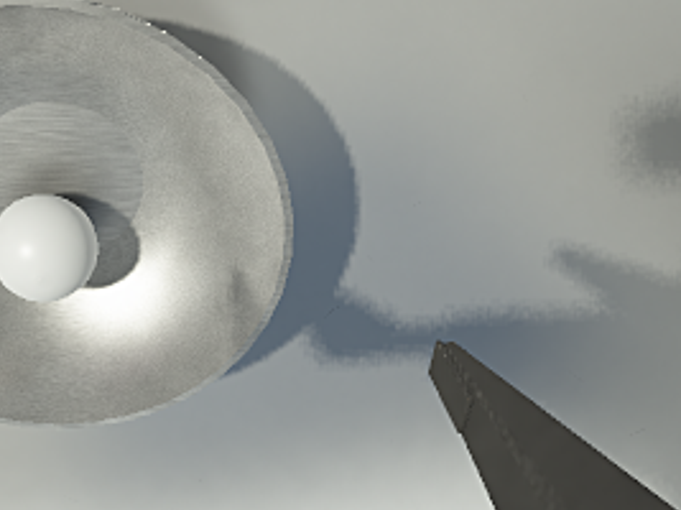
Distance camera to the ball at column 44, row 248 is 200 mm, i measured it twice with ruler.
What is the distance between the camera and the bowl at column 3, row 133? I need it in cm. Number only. 21
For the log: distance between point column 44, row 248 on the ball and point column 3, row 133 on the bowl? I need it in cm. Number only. 4.2
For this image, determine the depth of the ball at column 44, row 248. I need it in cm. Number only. 20
